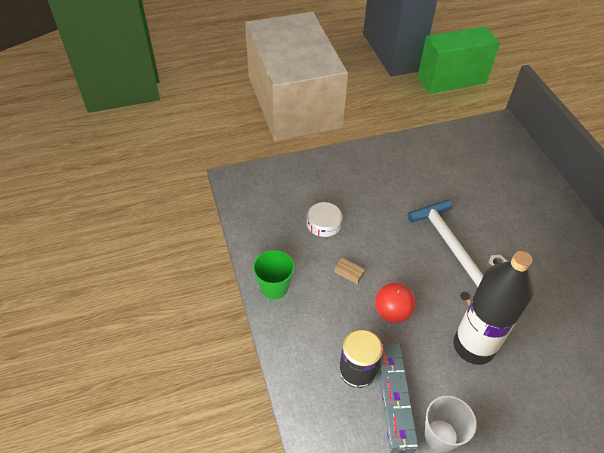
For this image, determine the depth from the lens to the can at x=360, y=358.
approx. 103.9 centimeters
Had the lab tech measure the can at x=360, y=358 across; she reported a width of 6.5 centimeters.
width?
6.5 centimeters
